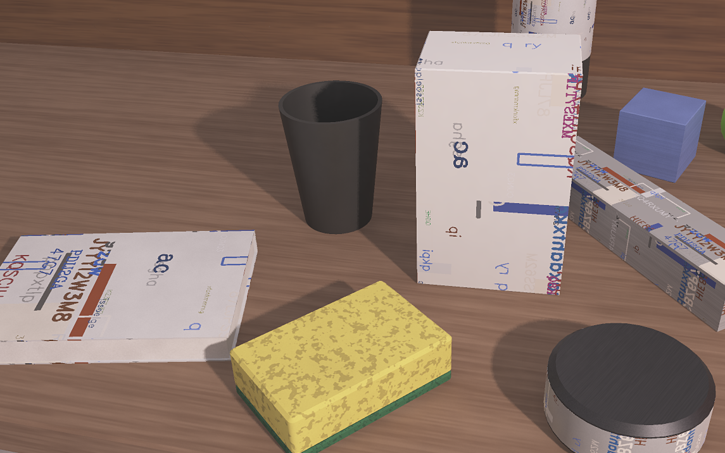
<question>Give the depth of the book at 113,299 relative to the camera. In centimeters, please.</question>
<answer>53 centimetres.</answer>
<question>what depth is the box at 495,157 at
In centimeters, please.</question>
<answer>49.7 centimetres.</answer>
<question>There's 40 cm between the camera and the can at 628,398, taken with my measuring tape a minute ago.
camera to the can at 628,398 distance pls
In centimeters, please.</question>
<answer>40 centimetres.</answer>
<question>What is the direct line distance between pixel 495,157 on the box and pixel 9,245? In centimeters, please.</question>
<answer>35.9 centimetres.</answer>
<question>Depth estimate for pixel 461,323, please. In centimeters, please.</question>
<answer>50.4 centimetres.</answer>
